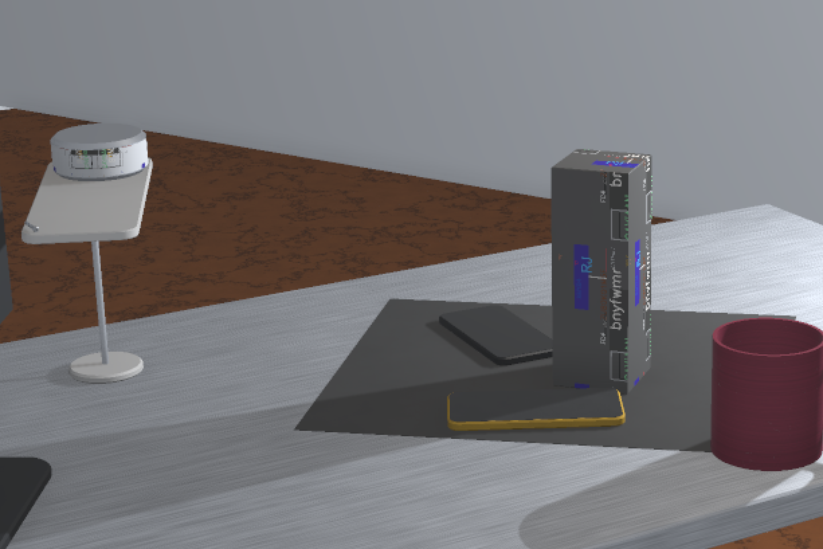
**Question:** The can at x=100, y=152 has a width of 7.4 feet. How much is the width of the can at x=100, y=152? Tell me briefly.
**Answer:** I think there's been a mix-up: it looks like 0.3 feet, not 7.4 feet.

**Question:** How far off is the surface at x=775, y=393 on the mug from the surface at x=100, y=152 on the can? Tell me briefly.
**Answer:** My estimate is 2.1 feet.

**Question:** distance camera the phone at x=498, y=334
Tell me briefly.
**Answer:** 6 feet, roughly.

